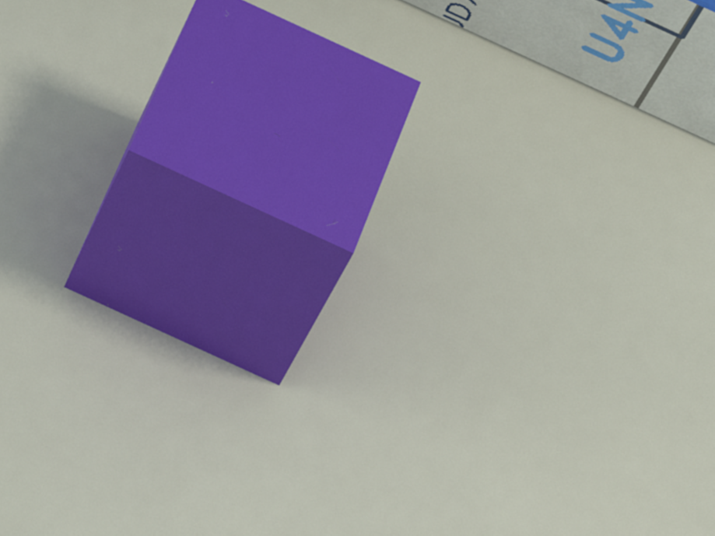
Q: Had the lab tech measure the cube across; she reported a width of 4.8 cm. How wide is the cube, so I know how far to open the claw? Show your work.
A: Physical size ≈ 4.8 cm (from the question)
No estimate is needed, so the answer is 4.8 cm.
